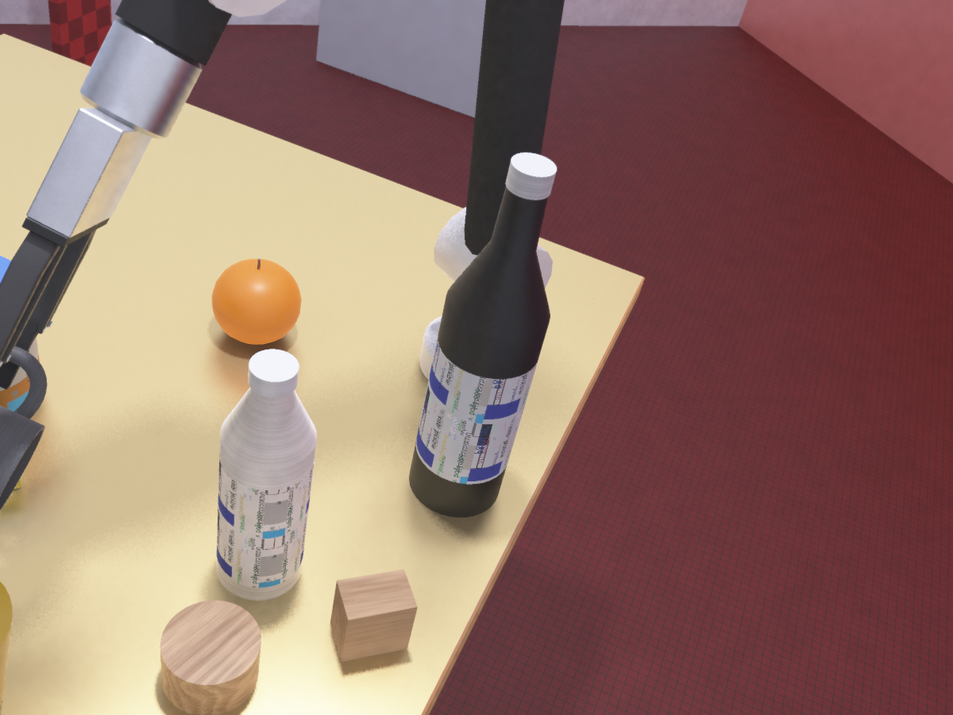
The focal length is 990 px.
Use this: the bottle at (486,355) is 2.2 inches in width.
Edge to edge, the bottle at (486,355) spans 2.2 inches.
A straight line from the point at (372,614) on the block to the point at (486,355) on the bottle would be 5.7 inches long.
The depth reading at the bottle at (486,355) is 20.6 inches.
